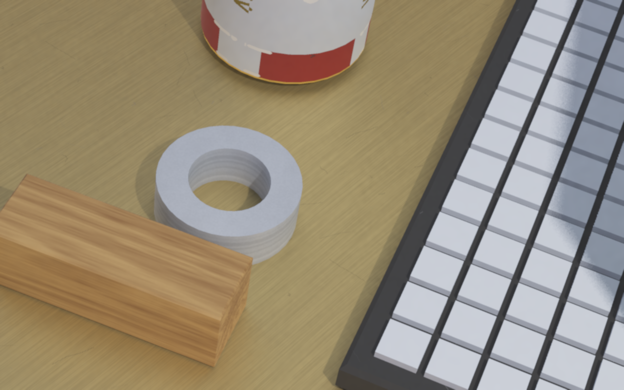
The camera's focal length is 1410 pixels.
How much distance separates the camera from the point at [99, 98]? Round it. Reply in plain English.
Somewhere near 0.59 m.
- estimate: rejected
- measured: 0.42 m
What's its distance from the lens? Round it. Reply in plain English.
0.42 m.
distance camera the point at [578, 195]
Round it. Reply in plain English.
0.4 m.
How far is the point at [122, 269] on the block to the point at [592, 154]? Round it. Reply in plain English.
I get 0.15 m.
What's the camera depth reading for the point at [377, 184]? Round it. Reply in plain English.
0.41 m from the camera.
